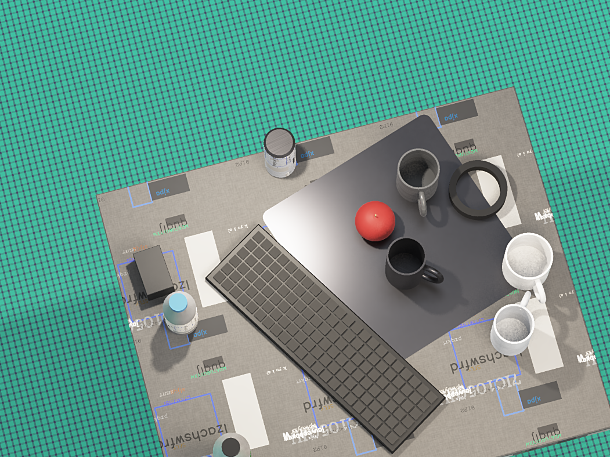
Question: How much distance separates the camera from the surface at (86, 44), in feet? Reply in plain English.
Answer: 19.1ft.

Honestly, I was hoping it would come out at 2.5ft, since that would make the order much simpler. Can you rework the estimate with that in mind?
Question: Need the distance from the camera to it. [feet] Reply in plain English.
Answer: 19.1ft from the camera.

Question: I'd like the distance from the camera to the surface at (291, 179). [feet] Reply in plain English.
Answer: Roughly 15.7ft.

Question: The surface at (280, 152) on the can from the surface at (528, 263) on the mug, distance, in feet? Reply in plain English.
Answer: The distance is about 1.5ft.

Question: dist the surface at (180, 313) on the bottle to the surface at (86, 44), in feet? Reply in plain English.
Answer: 4.4ft

